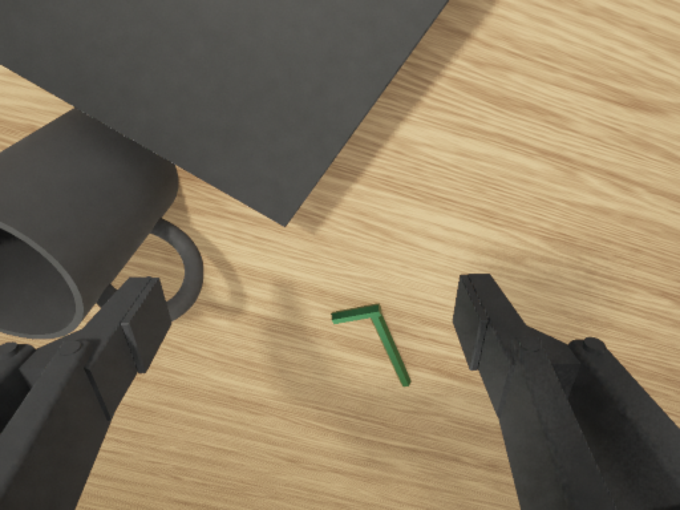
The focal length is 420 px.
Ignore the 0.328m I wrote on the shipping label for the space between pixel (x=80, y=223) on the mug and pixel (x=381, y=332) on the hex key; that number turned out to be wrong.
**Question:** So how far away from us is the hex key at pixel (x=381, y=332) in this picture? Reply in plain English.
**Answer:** The range from the camera to the hex key at pixel (x=381, y=332) is 0.281m.

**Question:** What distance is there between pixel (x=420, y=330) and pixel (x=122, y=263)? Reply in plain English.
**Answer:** The direct distance between pixel (x=420, y=330) and pixel (x=122, y=263) works out to 0.187m.

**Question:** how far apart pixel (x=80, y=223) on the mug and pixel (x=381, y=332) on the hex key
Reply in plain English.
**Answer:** The Euclidean distance from pixel (x=80, y=223) on the mug to pixel (x=381, y=332) on the hex key measures 0.187m.

